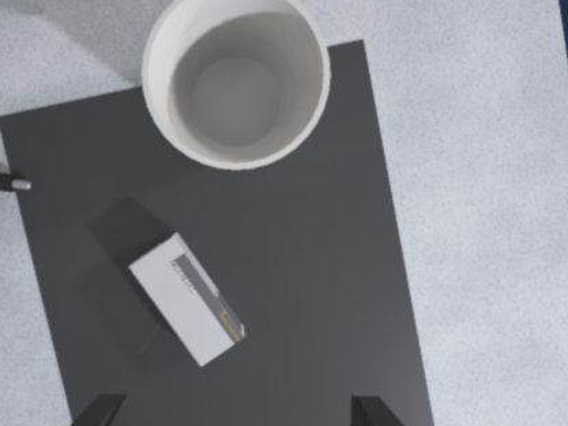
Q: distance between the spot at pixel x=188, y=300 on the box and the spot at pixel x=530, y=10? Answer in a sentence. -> It comes to 285 mm.
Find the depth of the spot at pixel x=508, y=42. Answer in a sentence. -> I'd estimate 336 mm.
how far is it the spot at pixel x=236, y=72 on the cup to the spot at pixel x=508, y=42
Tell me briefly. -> ~176 mm
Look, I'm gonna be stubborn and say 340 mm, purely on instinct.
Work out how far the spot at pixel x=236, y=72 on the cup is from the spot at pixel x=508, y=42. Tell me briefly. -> Straight line: 176 mm.
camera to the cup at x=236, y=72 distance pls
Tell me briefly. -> Looks like 316 mm.
